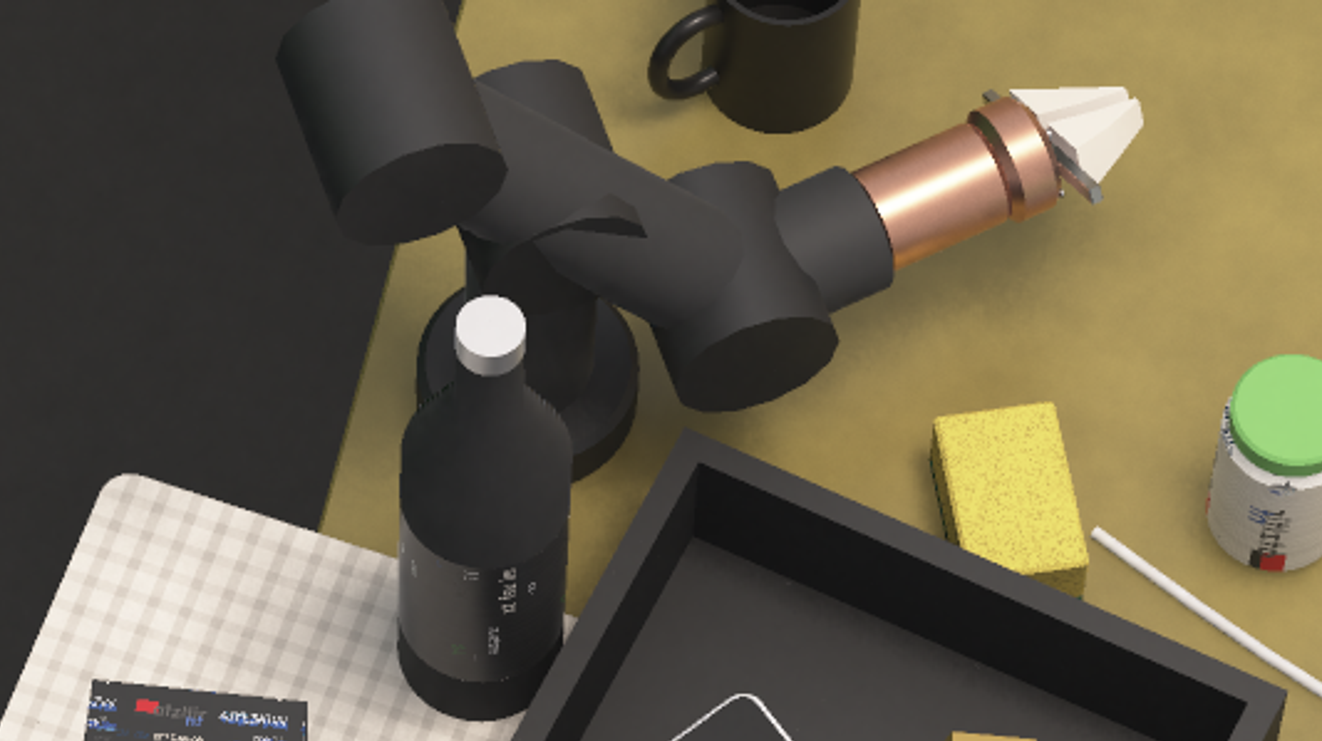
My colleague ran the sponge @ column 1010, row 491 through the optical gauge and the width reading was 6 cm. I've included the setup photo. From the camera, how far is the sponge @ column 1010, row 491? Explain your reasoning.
Actual size ~ 6.0 cm, as given
Edge pixels: (942, 522), (1073, 494)
Size in the image = sqrt((1073 - 942)**2 + (522 - 494)**2) = 134 px
Focal length ~ 8970 px
Distance from the camera = focal length * actual size / size in the image = 8970 * 6.0 / 134 = 401.6 cm
